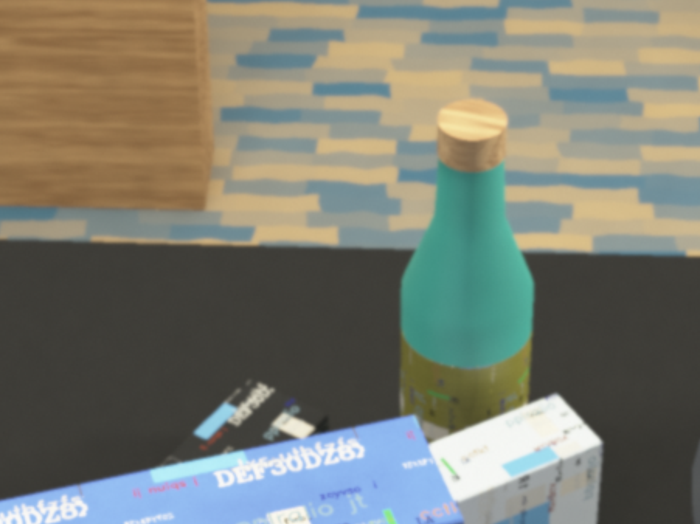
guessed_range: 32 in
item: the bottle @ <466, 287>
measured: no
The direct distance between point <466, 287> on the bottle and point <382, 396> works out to 7.5 in.
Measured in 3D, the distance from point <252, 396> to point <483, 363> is 5.9 in.
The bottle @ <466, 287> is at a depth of 43.9 in.
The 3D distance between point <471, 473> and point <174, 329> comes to 10.8 in.
